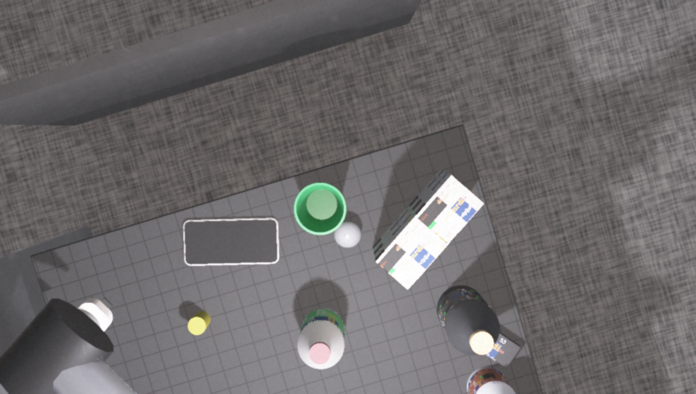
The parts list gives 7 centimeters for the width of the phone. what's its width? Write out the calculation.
True size = 7.0 cm (given)
So the width is 7.0 cm.
